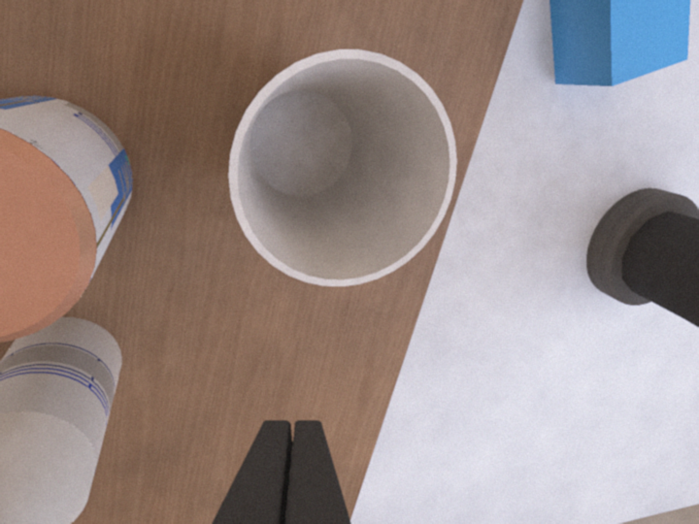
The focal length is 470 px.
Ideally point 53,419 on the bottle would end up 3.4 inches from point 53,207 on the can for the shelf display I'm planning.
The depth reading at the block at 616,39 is 10 inches.
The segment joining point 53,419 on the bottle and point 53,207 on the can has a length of 4 inches.
